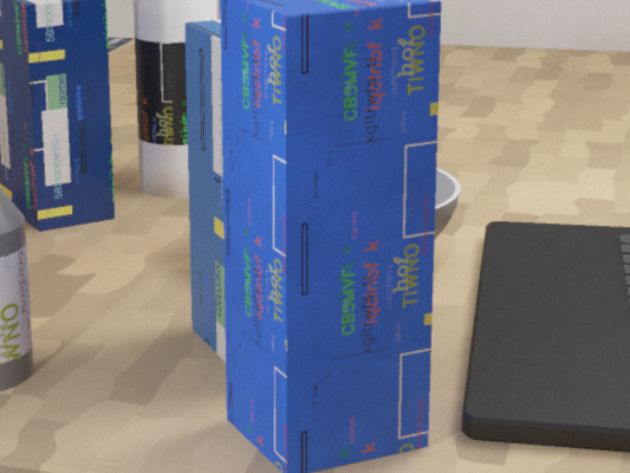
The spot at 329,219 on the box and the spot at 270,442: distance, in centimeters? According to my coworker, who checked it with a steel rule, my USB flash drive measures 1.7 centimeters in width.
about 11.3 centimeters
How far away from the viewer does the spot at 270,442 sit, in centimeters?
about 68.6 centimeters
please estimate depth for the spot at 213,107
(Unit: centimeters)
about 76.1 centimeters
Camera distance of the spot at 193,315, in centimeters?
about 83.5 centimeters
